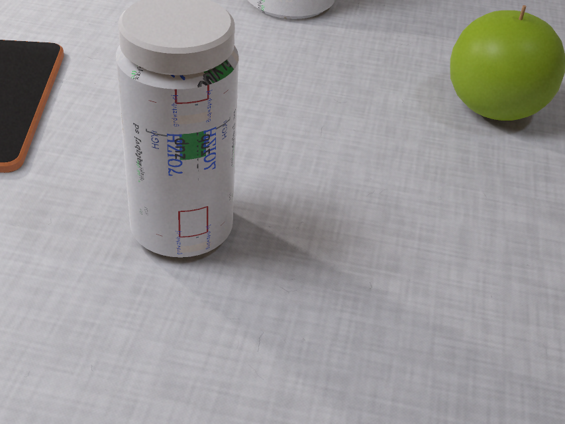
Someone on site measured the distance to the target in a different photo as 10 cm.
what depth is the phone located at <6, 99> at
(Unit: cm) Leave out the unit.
55.5

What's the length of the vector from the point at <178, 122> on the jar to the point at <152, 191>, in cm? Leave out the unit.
5

